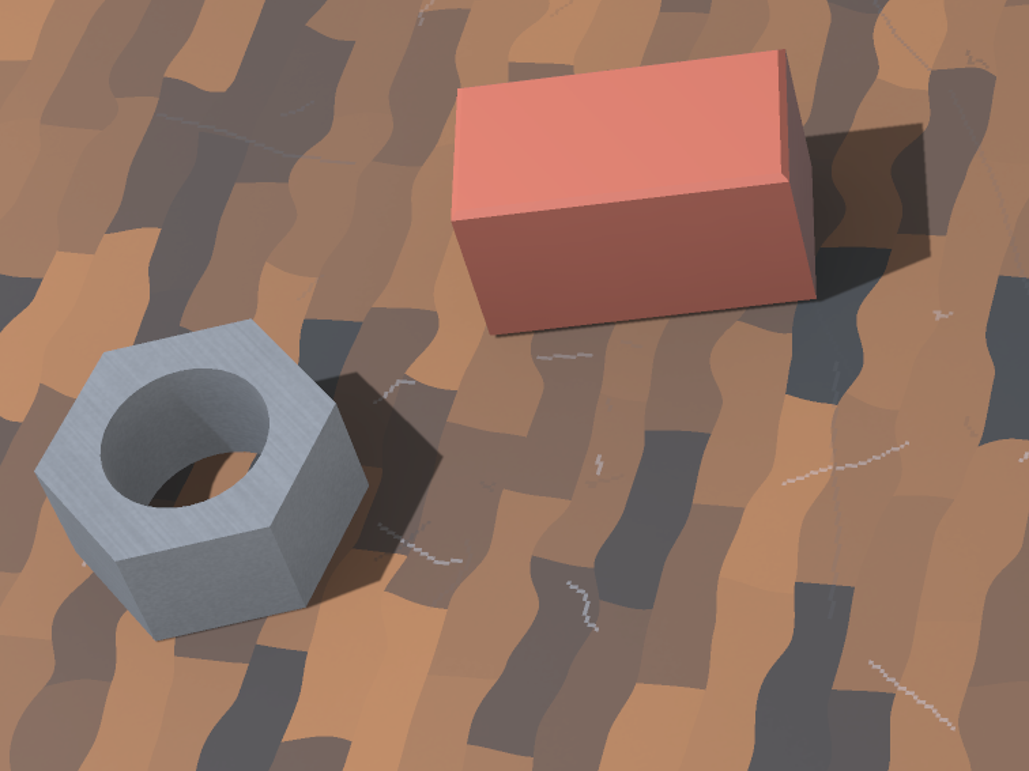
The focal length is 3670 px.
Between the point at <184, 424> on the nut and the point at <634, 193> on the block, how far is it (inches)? ~3 inches
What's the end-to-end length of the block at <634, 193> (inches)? Somewhere around 2.2 inches.
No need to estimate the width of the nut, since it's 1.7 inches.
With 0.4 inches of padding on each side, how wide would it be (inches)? Going by the figure you gave, it's 2.5 inches.
